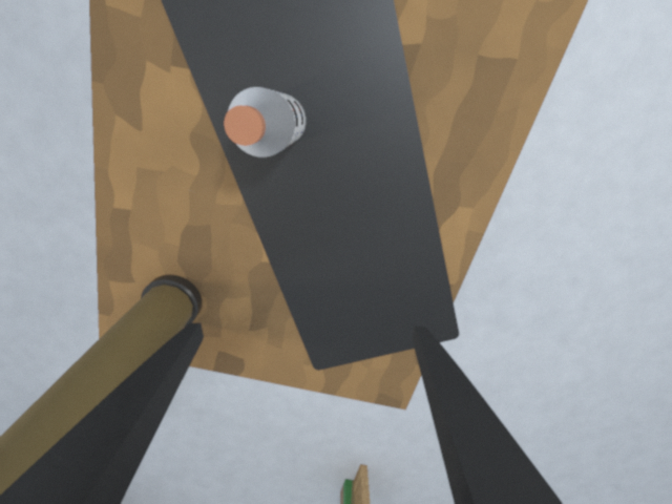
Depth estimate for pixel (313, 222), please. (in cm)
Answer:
49.8 centimeters
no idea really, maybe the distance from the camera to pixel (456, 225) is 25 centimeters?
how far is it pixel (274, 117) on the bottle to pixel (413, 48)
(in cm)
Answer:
22.9 centimeters
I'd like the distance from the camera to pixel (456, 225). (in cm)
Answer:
49.9 centimeters
